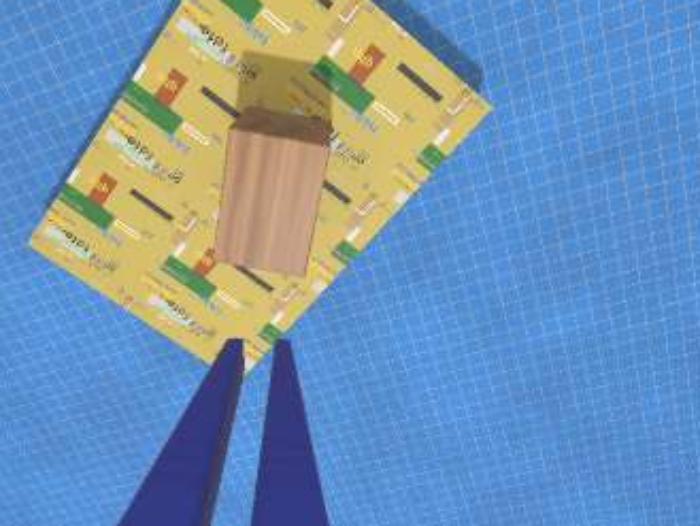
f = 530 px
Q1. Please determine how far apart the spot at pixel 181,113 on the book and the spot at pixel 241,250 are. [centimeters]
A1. 7.7

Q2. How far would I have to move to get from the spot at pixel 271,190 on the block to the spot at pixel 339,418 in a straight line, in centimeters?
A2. 20.1

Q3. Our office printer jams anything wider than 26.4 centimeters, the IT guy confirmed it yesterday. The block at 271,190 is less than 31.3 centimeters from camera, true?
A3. Yes.

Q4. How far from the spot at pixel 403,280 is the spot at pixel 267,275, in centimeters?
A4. 8.2

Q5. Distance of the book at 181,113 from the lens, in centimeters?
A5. 23.9

